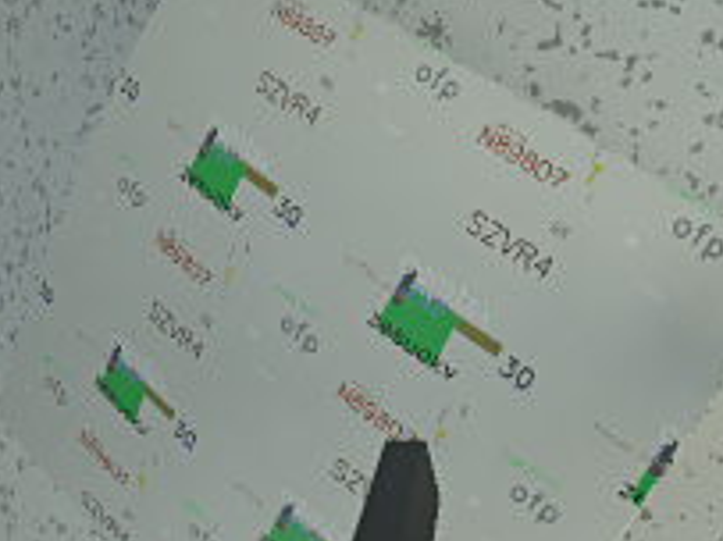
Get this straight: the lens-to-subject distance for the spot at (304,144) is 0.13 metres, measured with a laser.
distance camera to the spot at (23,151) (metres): 0.222
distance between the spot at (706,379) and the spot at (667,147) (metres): 0.054
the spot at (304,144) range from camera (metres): 0.13
